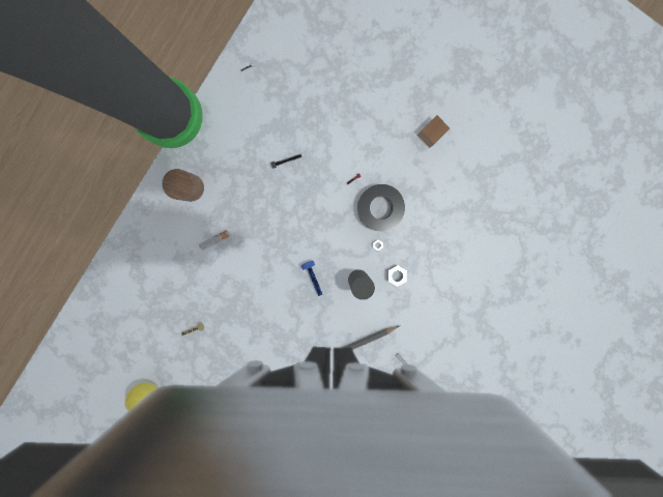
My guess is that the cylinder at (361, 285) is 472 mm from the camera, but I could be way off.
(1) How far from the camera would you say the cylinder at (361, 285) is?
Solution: approx. 414 mm
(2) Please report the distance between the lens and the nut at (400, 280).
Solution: approx. 469 mm
